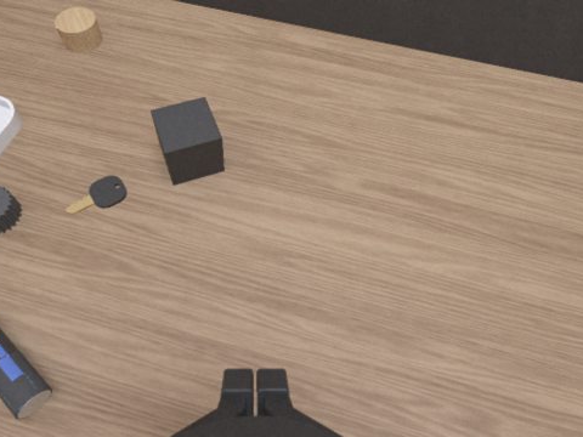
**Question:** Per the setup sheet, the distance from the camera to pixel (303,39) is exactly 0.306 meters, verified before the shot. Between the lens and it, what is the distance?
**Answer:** It's 0.306 meters away.

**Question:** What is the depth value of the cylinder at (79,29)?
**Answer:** That's 0.267 meters.

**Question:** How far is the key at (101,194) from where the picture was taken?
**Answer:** That's 0.225 meters.

